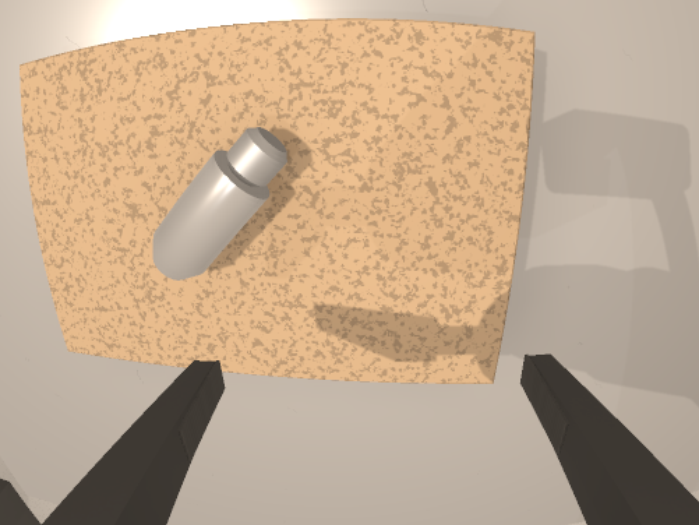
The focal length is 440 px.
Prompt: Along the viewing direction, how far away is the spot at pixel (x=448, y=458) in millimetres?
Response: Approx. 215 mm.

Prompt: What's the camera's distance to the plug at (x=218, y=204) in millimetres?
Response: Approx. 121 mm.

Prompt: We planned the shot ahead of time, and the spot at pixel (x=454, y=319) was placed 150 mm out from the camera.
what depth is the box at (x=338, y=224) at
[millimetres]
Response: Approx. 141 mm.

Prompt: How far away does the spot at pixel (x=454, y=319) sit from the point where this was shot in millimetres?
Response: 150 mm.

